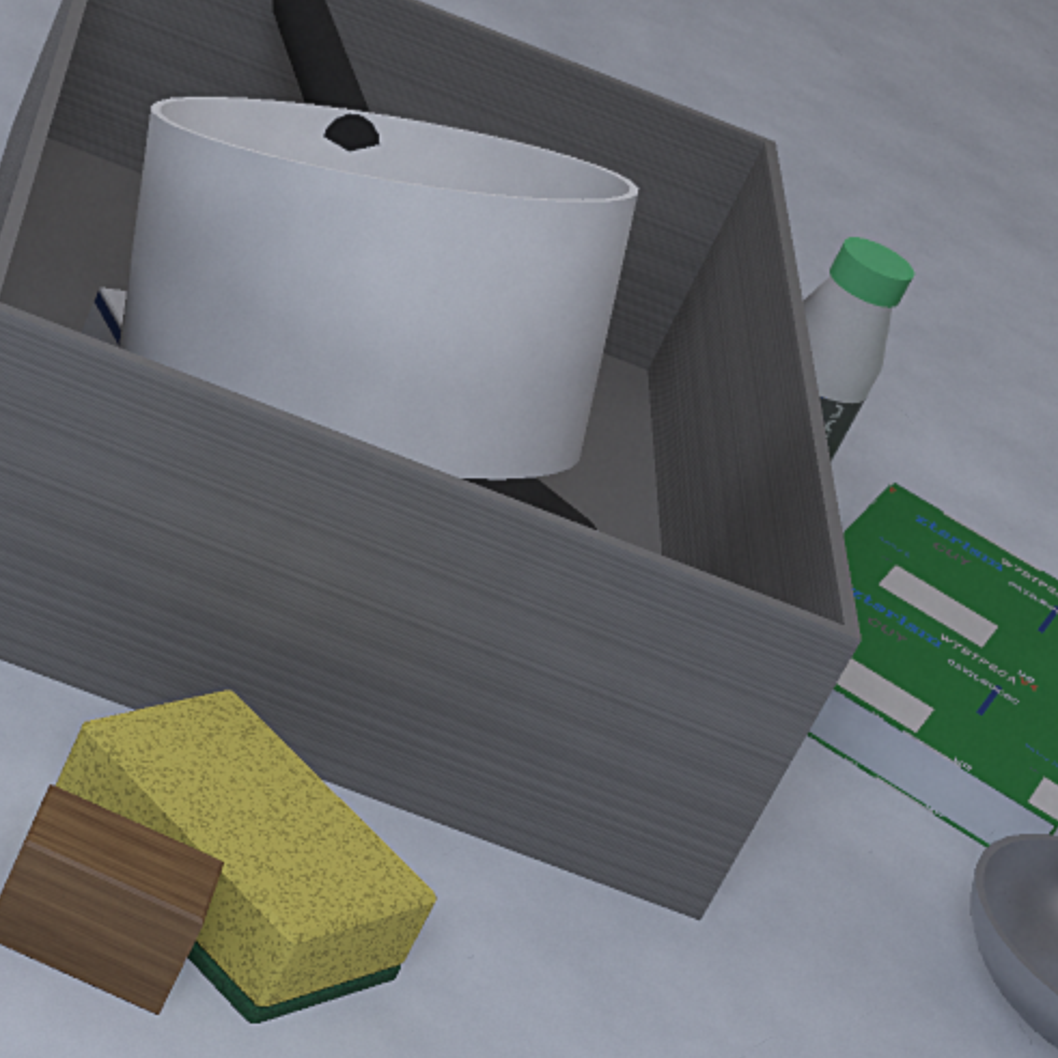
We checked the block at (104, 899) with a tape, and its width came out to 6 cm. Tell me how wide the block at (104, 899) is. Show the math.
Actual span ≈ 6.0 cm (from the question)
There's nothing to calculate: the width is 6.0 cm.
